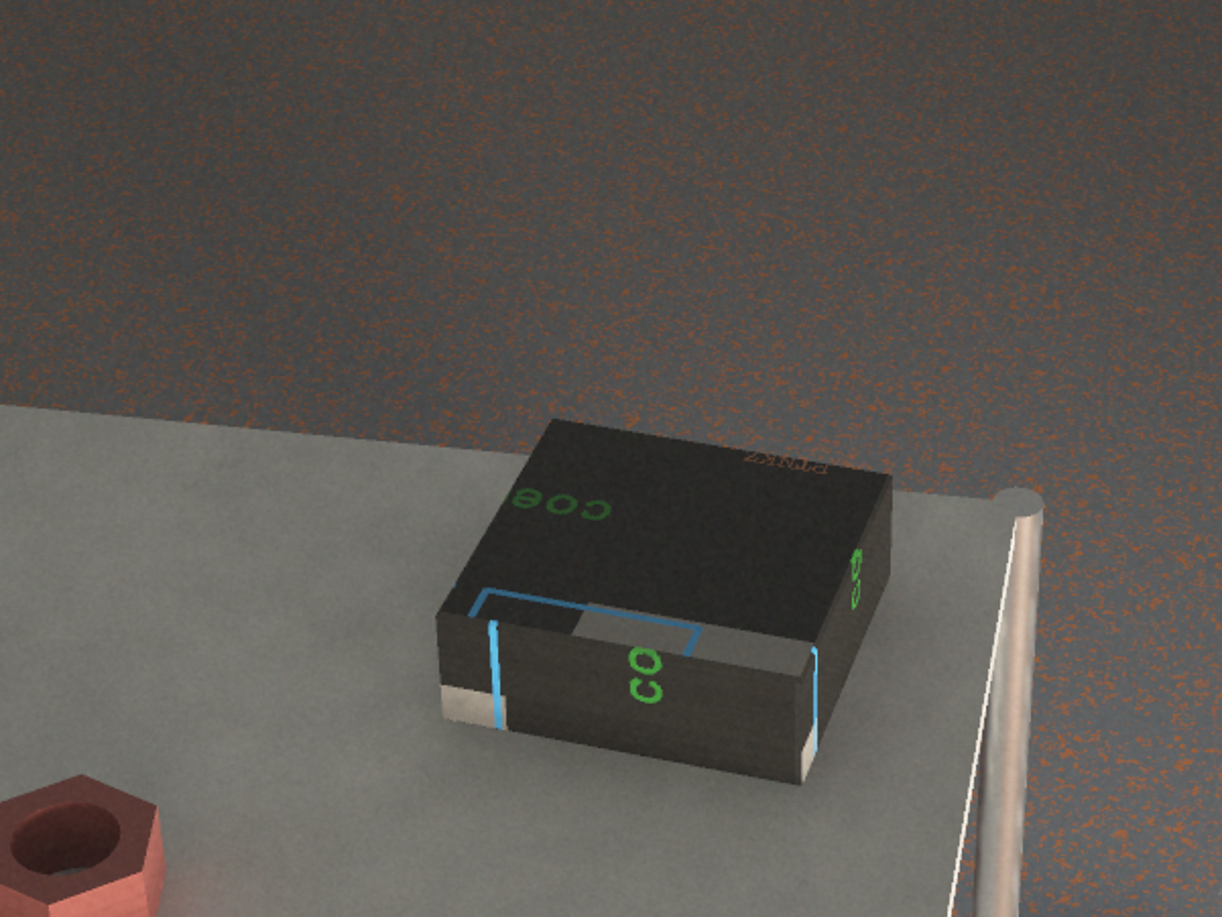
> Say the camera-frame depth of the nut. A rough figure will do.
62 cm
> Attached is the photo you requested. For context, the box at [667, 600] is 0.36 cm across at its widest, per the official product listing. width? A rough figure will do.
Roughly 8 cm. The 0.36 cm figure must have the wrong number or unit.
